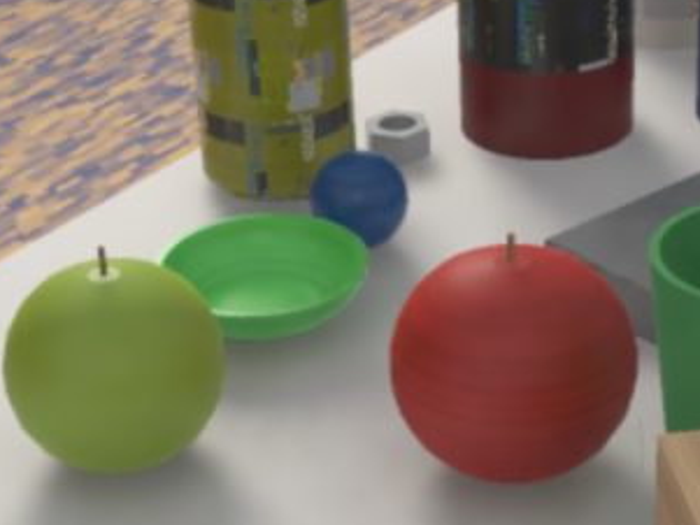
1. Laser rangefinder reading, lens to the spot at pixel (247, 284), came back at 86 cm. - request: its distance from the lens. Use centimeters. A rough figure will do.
86
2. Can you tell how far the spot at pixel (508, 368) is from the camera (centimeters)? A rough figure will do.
69
